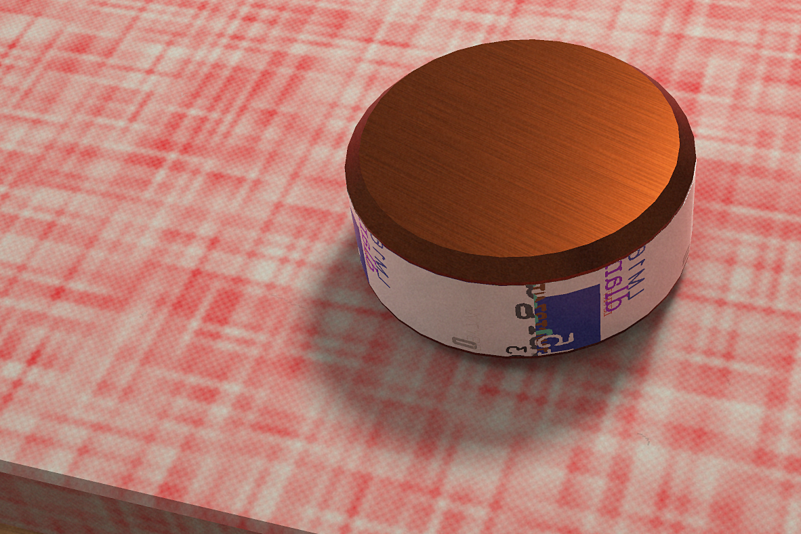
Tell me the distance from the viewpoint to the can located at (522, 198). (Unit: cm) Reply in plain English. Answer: Its depth is about 32 centimeters.
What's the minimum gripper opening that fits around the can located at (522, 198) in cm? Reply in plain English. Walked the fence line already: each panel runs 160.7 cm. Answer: About 8.1 centimeters across.
